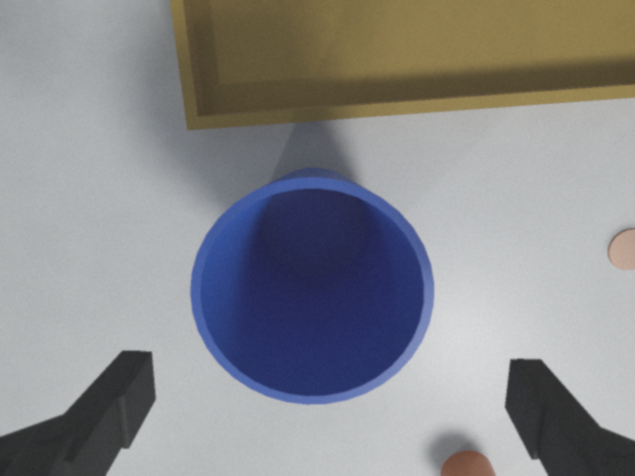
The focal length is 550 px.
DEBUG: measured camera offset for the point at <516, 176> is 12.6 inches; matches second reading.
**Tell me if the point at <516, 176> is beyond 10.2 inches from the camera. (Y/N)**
Y.

